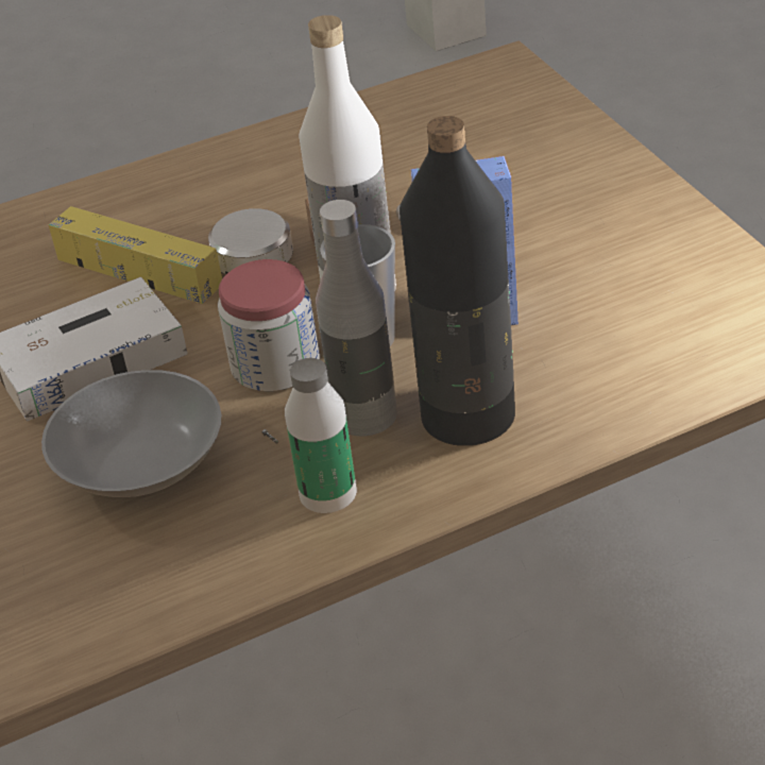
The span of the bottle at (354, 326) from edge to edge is 0.06m.
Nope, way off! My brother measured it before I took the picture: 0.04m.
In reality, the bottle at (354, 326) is 0.04m wide.
